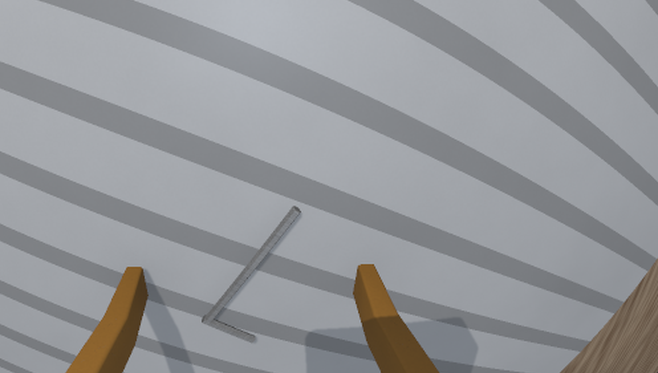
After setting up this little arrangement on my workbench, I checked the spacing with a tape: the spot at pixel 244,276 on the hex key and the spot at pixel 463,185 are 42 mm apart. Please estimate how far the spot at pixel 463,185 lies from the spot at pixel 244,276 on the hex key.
The answer is 42 mm.
